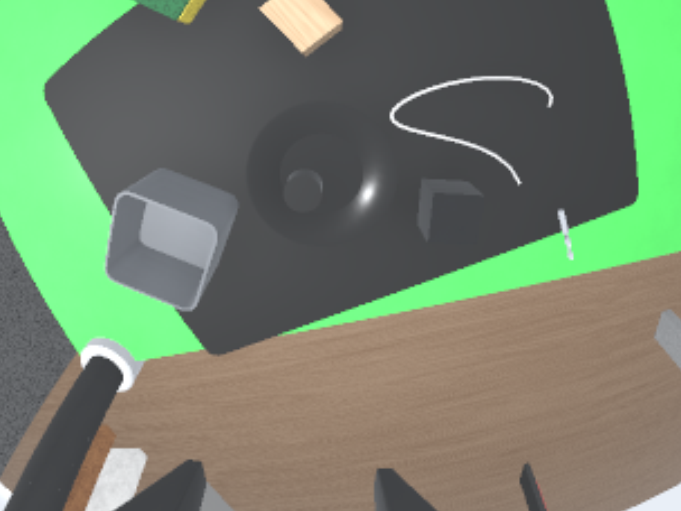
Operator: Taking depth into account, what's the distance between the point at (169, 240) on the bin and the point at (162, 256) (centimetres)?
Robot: Roughly 1.9 centimeters.
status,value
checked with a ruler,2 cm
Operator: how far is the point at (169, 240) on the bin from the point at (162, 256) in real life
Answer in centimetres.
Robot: 2 centimeters.
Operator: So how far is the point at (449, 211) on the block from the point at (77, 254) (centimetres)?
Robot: Roughly 45.2 centimeters.
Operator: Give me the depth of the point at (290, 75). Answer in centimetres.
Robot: Roughly 34.1 centimeters.
